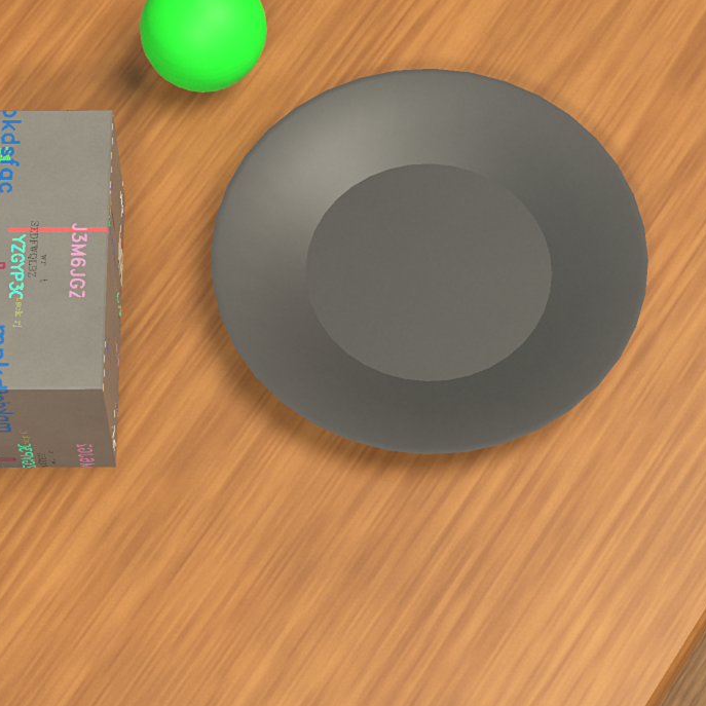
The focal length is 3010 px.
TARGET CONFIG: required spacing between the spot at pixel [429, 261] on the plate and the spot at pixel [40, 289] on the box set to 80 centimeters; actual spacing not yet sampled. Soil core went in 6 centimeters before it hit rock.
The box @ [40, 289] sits 123 centimeters from the camera.
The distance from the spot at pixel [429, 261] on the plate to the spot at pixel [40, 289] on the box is 18 centimeters.
